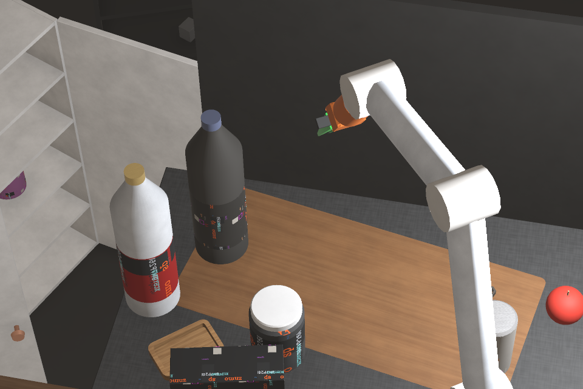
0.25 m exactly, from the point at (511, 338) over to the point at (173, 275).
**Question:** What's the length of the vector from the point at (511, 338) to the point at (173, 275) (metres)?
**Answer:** 0.25 m

